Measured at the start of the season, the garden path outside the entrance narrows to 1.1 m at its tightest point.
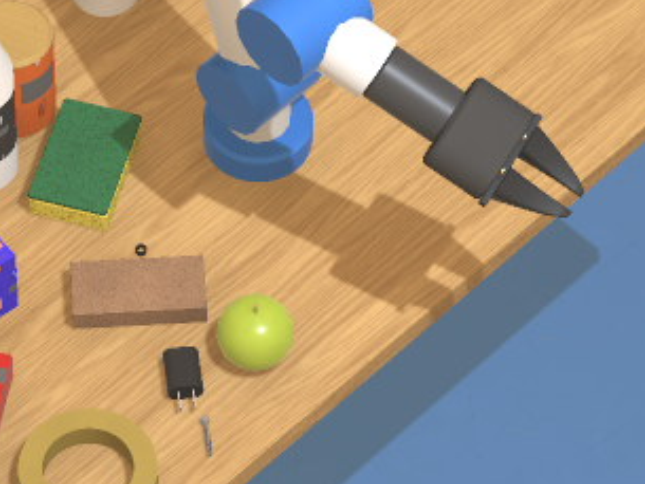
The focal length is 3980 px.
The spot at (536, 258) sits 4.5 m from the camera.
